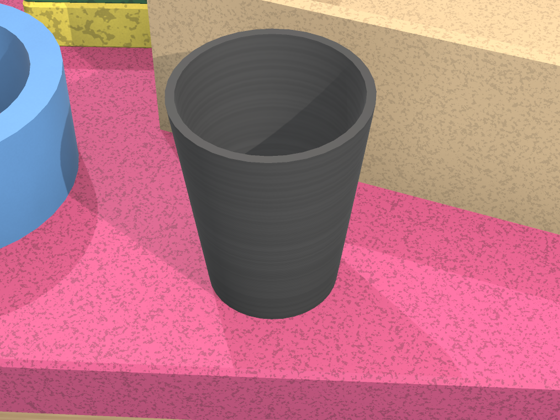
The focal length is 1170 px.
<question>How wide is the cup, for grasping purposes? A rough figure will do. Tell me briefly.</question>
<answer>0.06 m</answer>
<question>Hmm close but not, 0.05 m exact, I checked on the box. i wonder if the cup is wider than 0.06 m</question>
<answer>no</answer>
